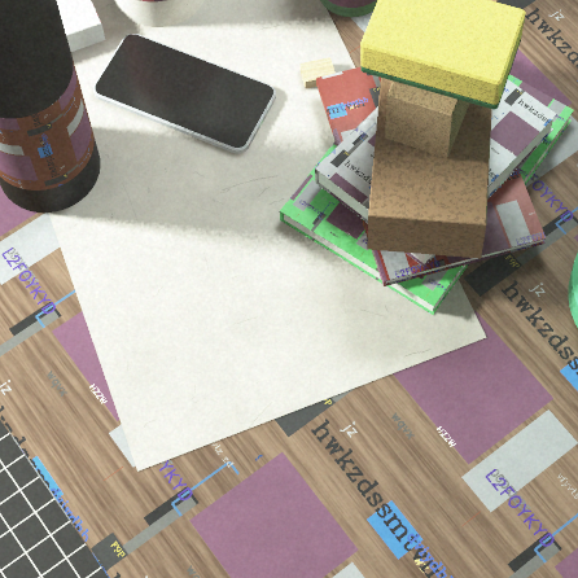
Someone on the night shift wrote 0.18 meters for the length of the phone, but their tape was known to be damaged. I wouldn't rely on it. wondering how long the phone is 0.15 meters
